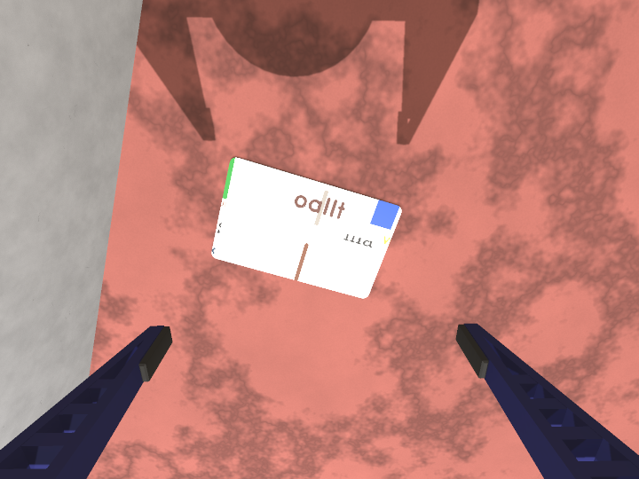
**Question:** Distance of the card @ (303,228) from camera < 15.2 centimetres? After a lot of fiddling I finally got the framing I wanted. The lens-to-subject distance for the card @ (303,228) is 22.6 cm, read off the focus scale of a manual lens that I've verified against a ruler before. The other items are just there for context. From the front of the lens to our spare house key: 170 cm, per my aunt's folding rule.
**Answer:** no

